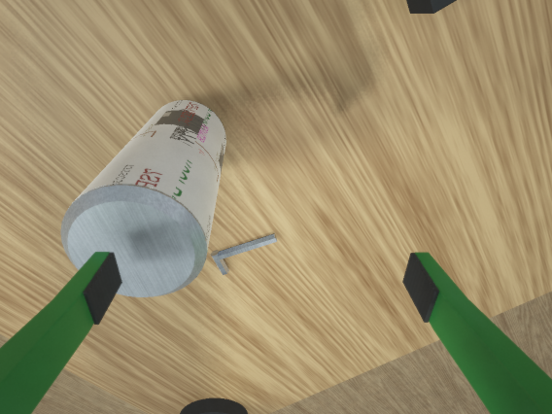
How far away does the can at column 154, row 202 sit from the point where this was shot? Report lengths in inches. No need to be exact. Close to 4 inches.
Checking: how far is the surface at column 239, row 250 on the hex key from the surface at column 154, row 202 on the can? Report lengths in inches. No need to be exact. Roughly 7 inches.
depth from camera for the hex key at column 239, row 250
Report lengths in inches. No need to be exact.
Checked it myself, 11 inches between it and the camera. Depth: 11 inches.
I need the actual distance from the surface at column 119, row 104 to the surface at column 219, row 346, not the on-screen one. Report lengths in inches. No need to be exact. It comes to 10 inches.
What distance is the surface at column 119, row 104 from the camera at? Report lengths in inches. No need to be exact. The camera is 9 inches from the surface at column 119, row 104.
